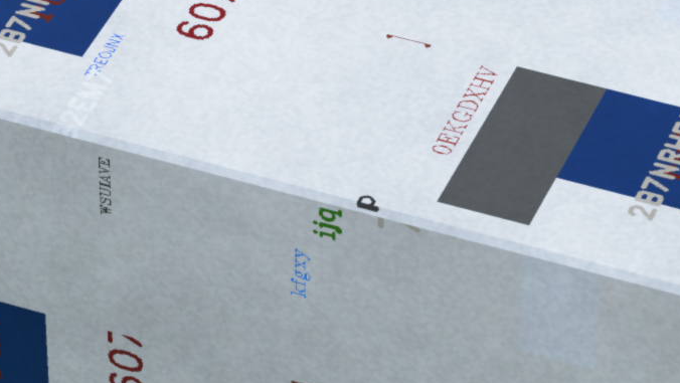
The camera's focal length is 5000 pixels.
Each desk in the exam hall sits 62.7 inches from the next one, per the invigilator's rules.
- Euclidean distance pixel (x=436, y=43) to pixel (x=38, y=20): 1.9 inches
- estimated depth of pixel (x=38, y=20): 23.5 inches
